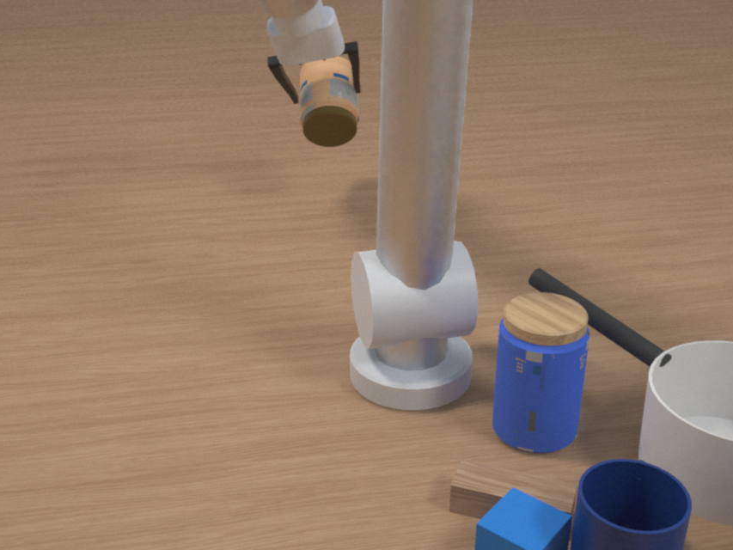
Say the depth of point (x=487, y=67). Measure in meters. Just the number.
2.172
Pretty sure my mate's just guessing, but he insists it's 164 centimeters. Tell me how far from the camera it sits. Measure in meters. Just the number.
2.172
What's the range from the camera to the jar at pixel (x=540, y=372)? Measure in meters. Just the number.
0.901
